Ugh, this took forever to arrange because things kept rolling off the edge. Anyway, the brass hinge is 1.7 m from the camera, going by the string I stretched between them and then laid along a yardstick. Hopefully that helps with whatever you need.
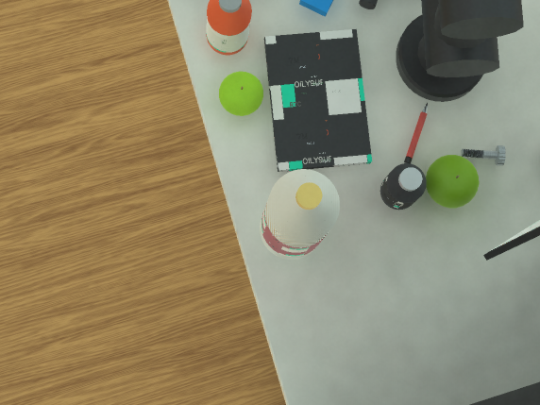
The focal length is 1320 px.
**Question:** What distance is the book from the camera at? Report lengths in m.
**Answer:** roughly 1.88 m

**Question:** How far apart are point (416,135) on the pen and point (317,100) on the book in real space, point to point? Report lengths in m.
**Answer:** roughly 0.15 m

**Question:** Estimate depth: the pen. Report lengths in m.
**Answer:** roughly 1.88 m

